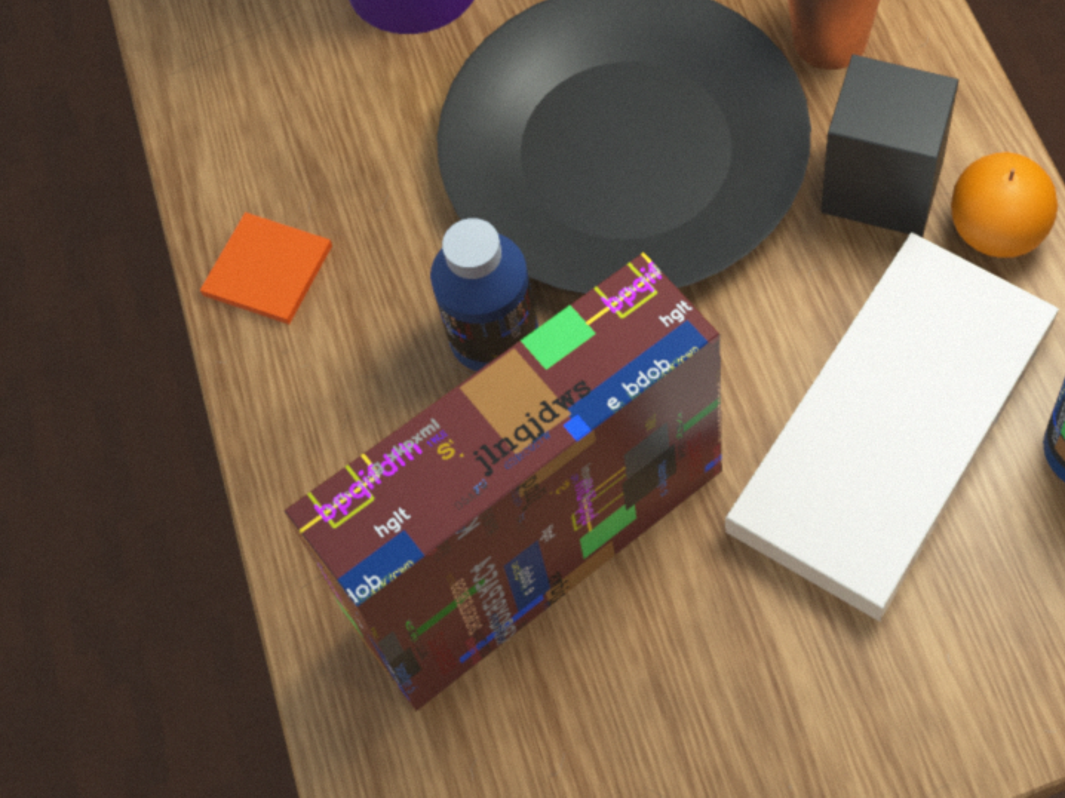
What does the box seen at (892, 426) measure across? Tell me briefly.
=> Around 98 millimetres, I'd say.
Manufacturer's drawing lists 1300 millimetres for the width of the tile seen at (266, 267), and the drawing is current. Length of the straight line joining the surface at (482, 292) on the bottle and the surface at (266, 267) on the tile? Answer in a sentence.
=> They're about 172 millimetres apart.
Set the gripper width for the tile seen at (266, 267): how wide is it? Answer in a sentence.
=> Roughly 59 millimetres. The 1300 millimetres figure must have the wrong number or unit.
